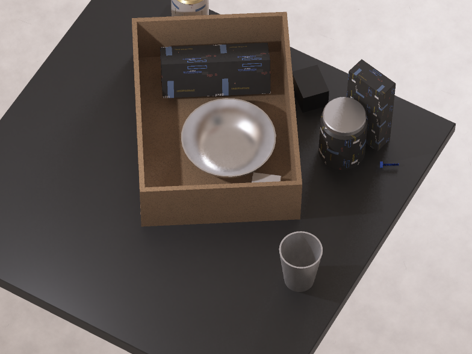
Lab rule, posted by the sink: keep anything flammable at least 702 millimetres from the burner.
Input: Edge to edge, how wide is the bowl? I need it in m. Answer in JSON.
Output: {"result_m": 0.18}
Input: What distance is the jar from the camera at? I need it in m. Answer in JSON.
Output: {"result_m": 4.79}
